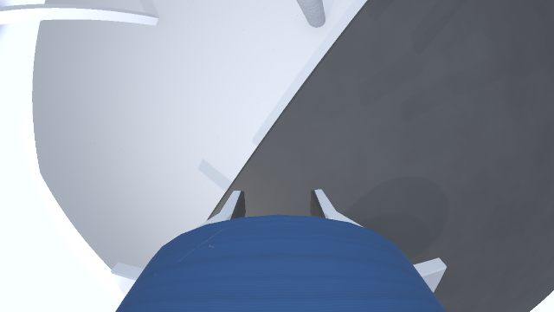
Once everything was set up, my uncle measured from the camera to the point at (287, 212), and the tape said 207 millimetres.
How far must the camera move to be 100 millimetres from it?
107 millimetres

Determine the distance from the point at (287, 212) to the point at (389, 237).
108 millimetres

